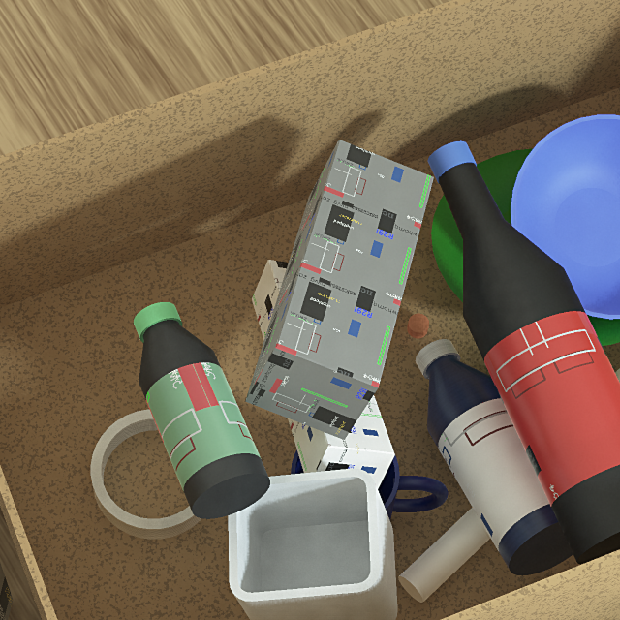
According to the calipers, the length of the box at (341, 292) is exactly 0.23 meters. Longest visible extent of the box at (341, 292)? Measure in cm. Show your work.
Real size = 23.0 cm (from the question)
Answer: 23.0 cm
